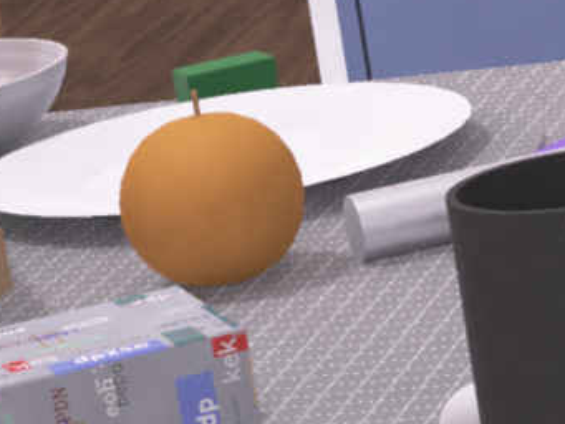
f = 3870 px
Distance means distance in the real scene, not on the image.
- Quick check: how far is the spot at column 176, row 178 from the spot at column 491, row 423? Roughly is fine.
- 0.41 metres
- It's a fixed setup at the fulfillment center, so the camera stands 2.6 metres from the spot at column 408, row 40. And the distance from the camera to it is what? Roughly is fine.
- 2.6 metres
